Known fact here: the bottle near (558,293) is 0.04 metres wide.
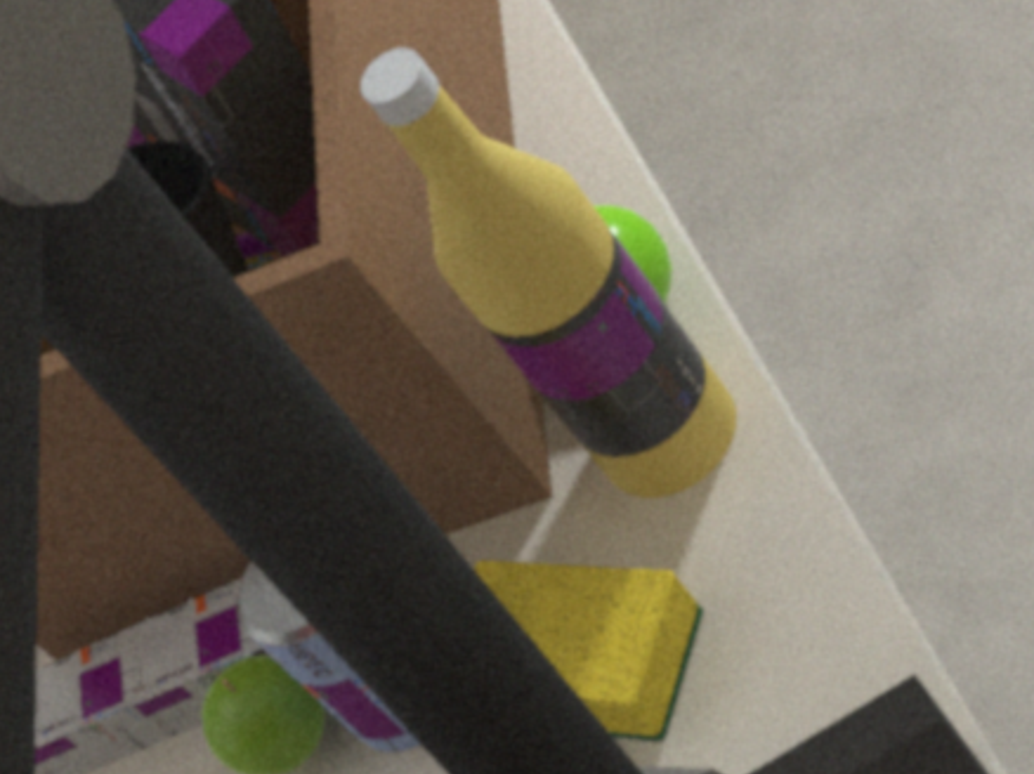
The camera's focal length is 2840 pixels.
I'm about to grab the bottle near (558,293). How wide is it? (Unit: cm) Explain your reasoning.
True size ≈ 4.0 cm (your figure)
Answer: 4.0 cm
